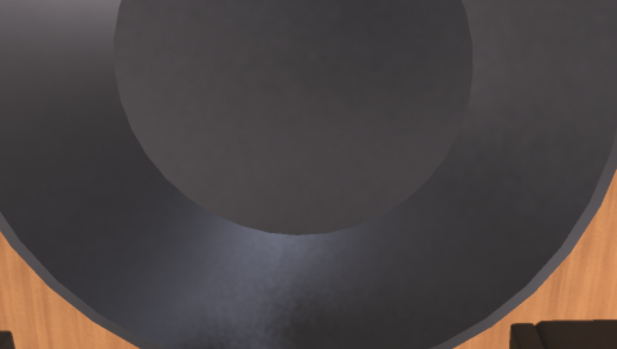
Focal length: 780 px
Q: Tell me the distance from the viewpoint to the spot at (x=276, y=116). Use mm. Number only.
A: 206
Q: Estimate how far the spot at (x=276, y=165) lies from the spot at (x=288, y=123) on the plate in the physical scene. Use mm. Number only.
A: 12
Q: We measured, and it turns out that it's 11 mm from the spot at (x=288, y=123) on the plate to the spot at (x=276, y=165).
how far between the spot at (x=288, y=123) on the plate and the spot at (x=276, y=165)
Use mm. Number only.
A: 11
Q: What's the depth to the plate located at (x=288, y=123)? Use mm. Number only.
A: 189
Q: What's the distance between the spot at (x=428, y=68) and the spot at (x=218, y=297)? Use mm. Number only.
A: 76
